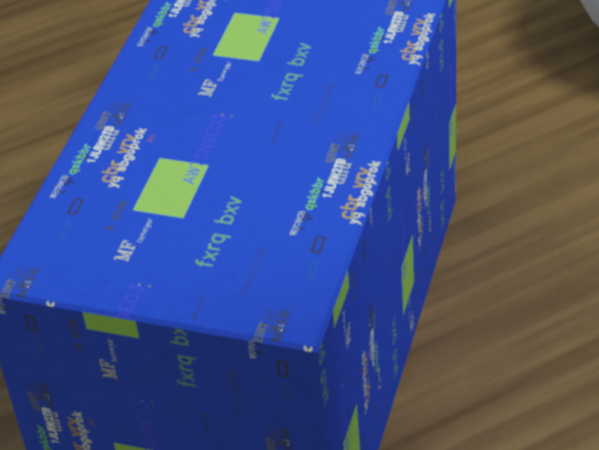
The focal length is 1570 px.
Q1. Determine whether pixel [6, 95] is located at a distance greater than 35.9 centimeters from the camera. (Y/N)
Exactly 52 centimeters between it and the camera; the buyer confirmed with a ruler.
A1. Y.

